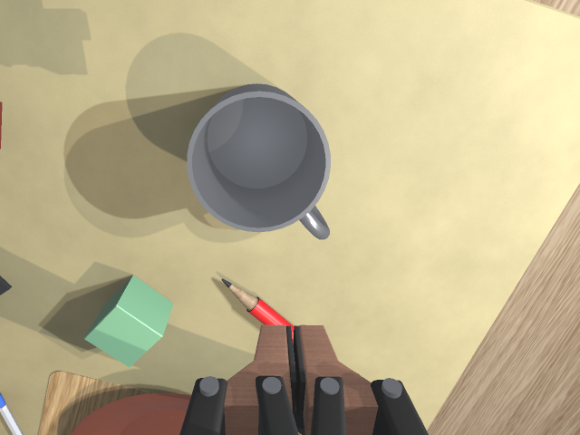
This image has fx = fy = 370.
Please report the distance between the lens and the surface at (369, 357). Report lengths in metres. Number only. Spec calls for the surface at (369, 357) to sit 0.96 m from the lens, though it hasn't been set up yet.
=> 0.388
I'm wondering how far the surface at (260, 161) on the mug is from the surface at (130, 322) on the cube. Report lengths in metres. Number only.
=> 0.168
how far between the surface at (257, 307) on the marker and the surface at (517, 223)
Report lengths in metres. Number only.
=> 0.243
